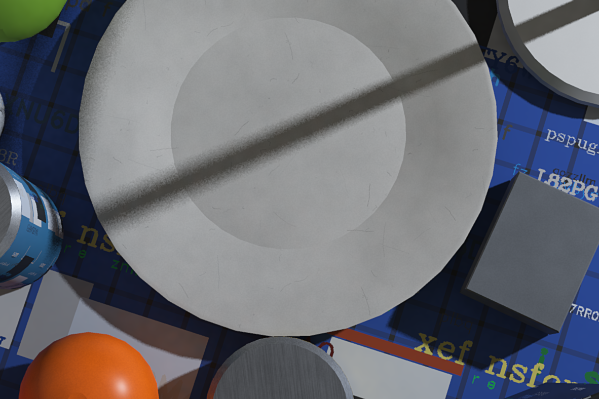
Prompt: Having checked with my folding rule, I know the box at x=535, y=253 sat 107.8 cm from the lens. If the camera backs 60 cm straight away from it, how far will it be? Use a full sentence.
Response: It works out to 167.8 cm.

